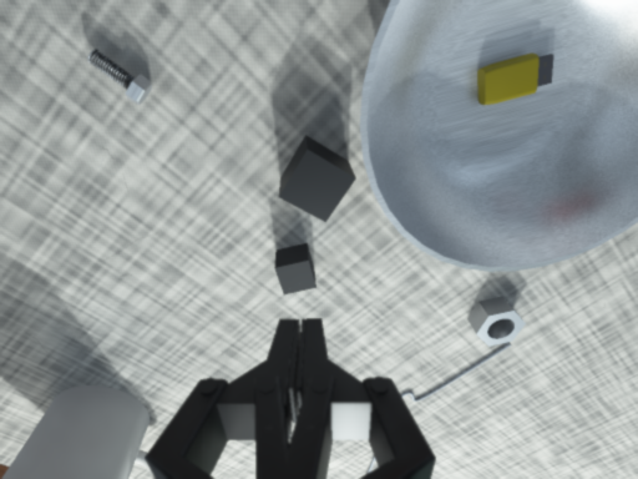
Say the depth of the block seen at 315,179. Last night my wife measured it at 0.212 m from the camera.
0.212 m.
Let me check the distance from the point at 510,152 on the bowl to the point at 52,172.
About 0.307 m.
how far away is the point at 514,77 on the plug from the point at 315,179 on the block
About 0.13 m.
